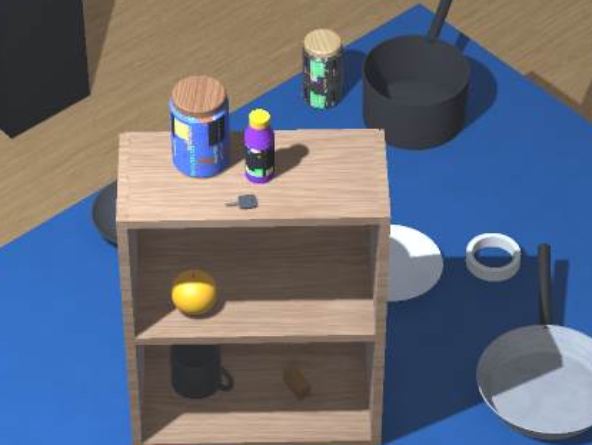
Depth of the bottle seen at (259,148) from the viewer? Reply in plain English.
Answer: 3.43 m.
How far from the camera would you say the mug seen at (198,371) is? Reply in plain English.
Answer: 3.82 m, roughly.
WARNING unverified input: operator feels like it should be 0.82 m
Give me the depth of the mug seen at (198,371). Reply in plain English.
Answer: I'd say 3.82 m.
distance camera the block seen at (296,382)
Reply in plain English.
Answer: About 3.86 m from the camera.
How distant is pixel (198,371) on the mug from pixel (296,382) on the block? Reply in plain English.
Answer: Roughly 0.17 m in a straight line.
